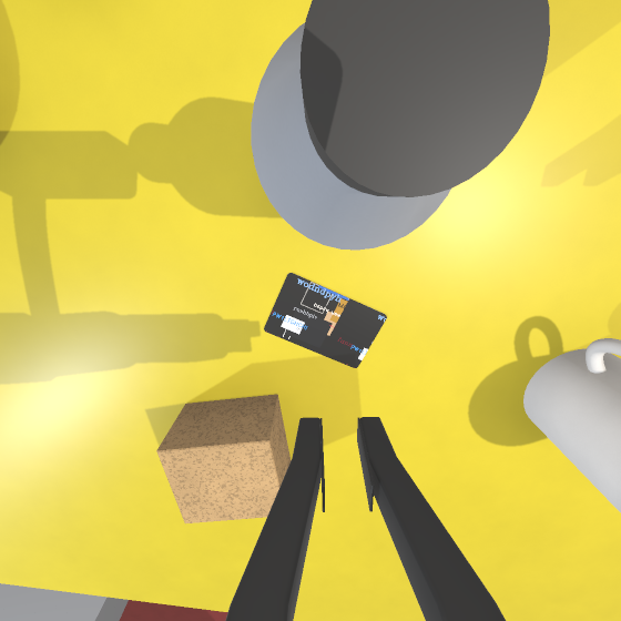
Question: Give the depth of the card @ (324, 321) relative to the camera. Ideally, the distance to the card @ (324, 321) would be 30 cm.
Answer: 25 cm, roughly.

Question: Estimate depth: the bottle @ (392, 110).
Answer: Roughly 4 cm from the viewpoint.

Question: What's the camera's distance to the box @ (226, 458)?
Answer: Roughly 23 cm from the viewpoint.

